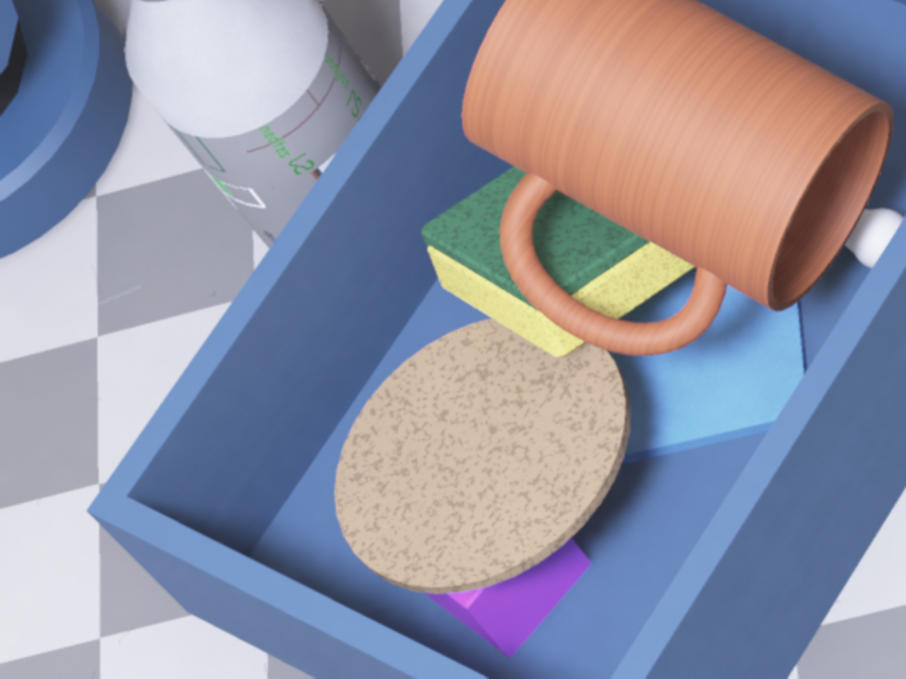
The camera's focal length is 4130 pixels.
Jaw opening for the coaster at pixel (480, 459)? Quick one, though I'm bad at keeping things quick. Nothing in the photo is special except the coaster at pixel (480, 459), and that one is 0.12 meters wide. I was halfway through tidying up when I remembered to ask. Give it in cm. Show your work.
Actual span = 12.0 cm (given)
There's nothing to calculate: the width is 12.0 cm.
